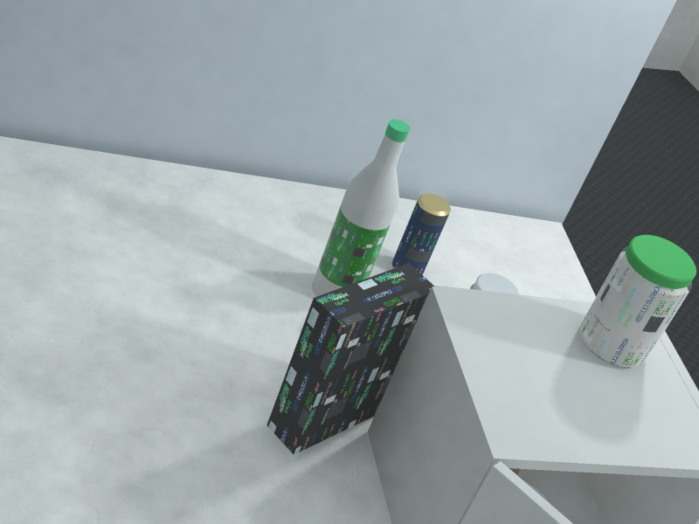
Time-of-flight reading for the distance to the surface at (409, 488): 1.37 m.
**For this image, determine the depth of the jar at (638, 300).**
About 1.3 m

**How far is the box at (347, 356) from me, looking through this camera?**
About 1.37 m

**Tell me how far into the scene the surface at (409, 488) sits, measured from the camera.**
1.37 m

